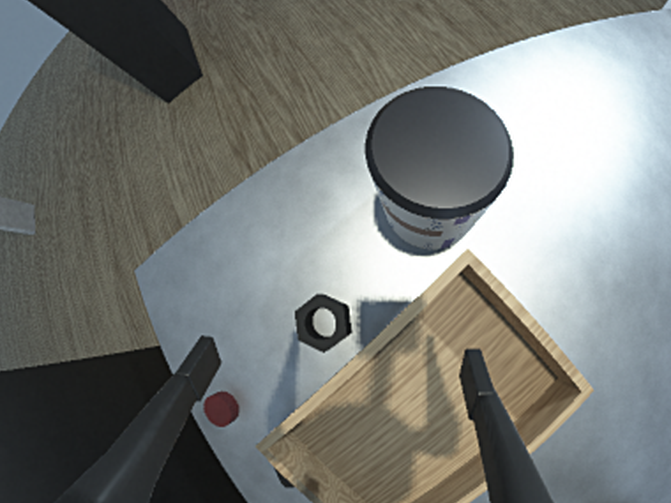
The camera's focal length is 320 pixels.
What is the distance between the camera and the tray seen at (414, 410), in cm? 22.4 centimetres.
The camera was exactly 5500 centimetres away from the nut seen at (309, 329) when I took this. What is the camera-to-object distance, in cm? 5500 centimetres can't be right. It looks like about 24.4 centimetres.
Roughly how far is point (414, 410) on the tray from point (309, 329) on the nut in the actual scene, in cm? 10.5 centimetres.
